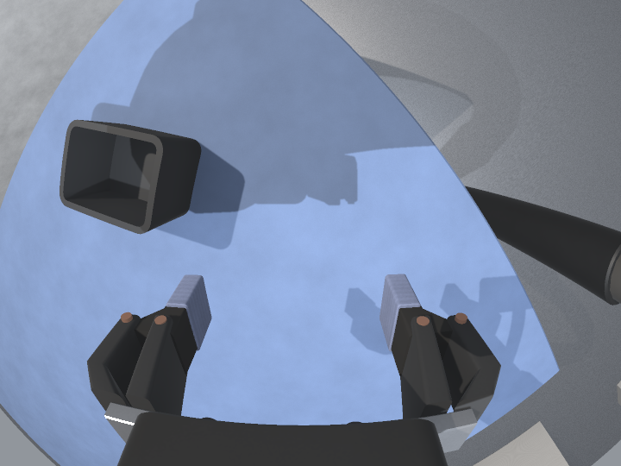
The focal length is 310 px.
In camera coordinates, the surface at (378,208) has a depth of 25.1 cm.
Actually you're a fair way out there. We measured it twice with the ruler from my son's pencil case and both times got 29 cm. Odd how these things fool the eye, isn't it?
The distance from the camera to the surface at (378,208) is 29 cm.
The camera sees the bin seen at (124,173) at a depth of 28.9 cm.
